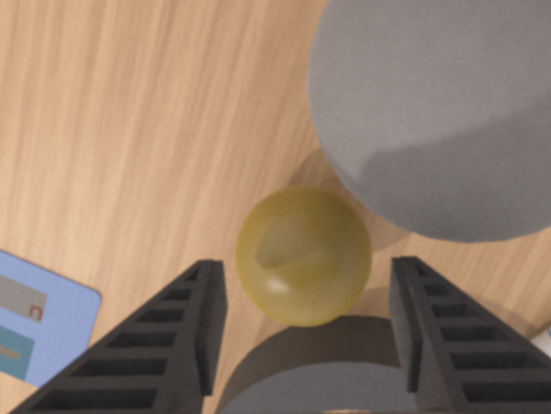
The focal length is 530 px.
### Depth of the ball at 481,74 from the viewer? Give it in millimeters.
79 mm

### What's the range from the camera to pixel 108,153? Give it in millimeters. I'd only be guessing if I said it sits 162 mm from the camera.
176 mm

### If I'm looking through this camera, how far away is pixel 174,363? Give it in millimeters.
94 mm

